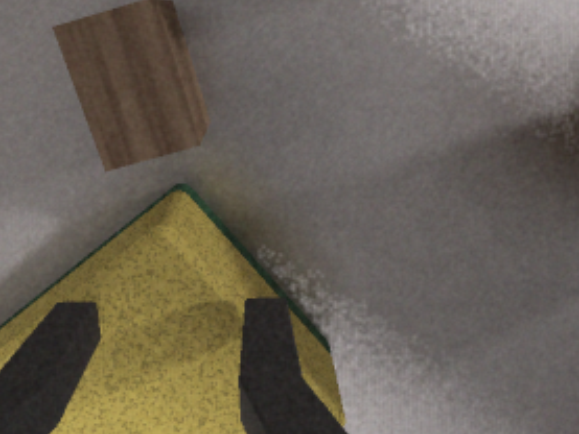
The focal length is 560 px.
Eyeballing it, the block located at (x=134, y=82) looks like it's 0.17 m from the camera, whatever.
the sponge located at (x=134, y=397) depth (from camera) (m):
0.135
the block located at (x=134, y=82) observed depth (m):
0.114
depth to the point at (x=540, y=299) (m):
0.171
